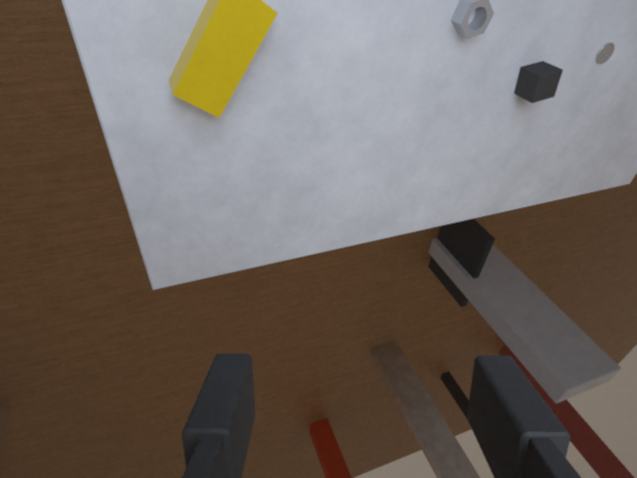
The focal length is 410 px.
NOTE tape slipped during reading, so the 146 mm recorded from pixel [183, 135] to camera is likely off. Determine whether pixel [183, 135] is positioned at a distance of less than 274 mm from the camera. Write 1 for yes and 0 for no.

0

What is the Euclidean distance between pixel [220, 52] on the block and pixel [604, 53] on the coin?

470 mm

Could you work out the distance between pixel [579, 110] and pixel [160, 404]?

2312 mm

